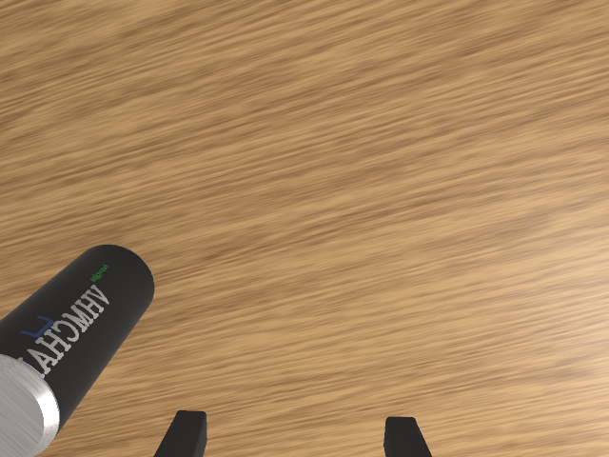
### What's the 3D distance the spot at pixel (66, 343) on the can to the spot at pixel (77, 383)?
1.8 cm

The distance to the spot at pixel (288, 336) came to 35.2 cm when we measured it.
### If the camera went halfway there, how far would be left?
17.6 cm

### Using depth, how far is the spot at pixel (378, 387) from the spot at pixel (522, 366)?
9.5 cm

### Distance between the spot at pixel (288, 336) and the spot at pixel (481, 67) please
20 cm

